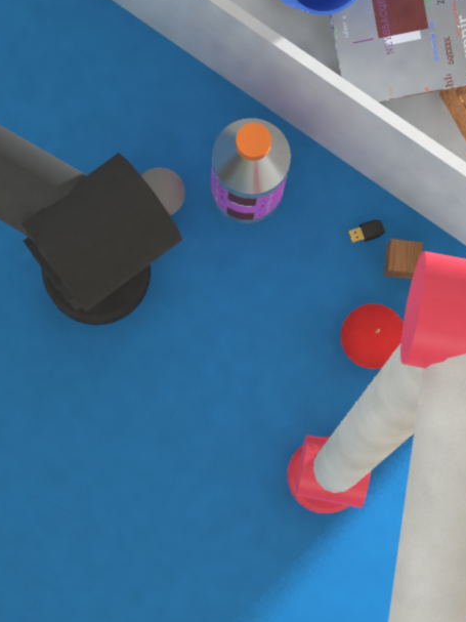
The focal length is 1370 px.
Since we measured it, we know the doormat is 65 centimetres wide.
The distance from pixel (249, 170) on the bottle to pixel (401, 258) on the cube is 19 centimetres.
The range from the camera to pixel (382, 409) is 79 centimetres.
